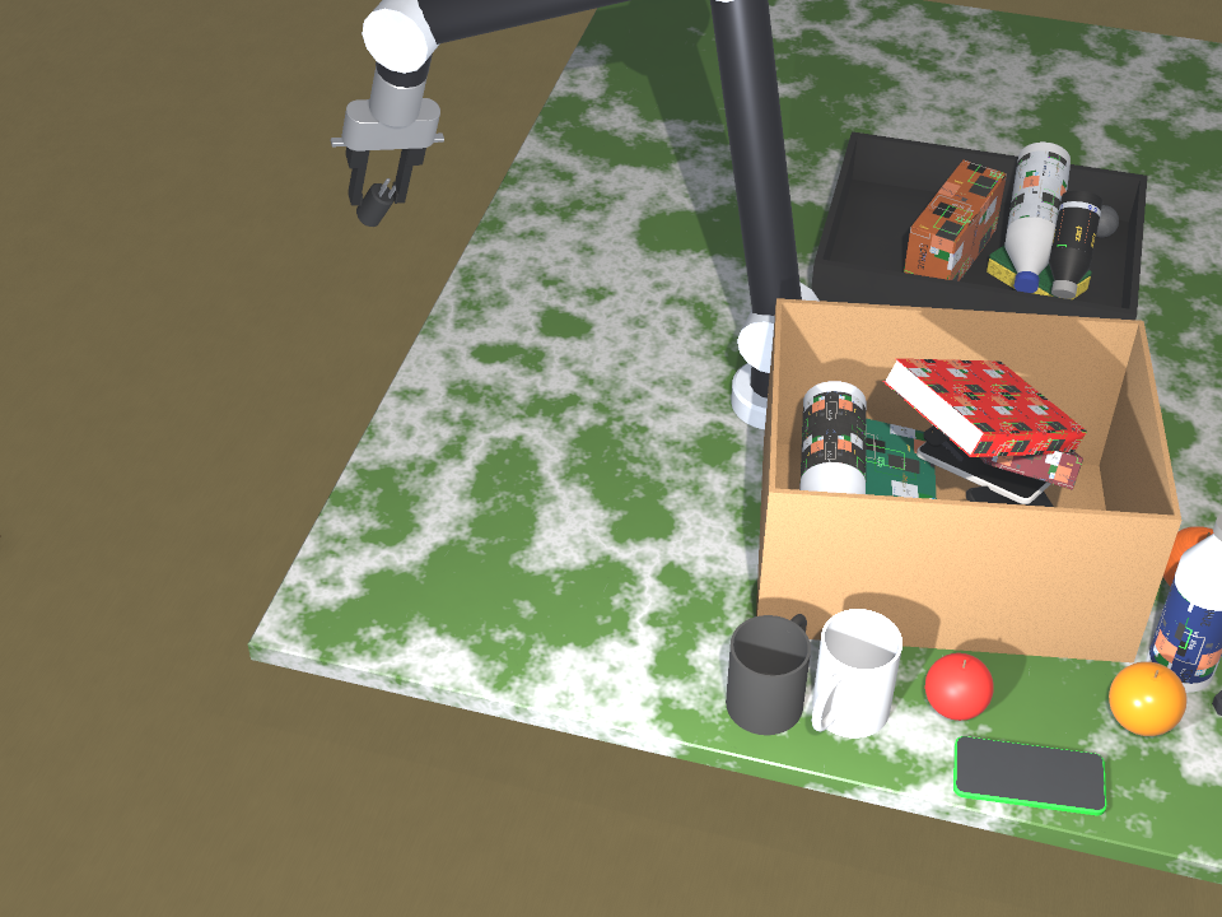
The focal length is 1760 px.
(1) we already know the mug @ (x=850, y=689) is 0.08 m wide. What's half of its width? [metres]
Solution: 0.04
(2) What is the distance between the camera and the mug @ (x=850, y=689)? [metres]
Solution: 1.8
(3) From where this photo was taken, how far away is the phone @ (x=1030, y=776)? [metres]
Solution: 1.81
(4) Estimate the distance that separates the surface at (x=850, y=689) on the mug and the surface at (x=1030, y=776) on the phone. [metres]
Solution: 0.21
